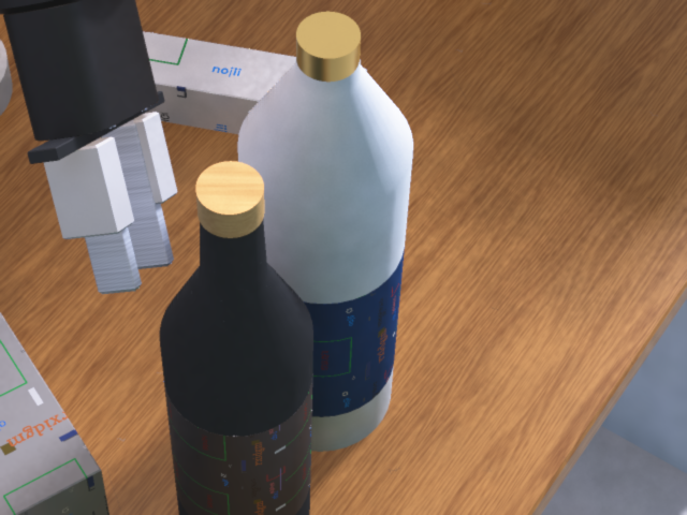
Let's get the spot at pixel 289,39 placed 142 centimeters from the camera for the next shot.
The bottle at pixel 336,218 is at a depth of 83 centimeters.
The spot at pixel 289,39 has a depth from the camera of 121 centimeters.
